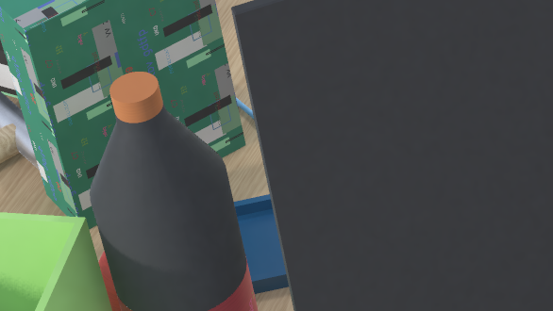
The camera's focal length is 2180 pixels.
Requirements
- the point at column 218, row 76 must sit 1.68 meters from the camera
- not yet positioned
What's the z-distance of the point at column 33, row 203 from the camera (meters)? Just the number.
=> 1.74
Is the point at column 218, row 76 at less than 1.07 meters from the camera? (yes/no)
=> no
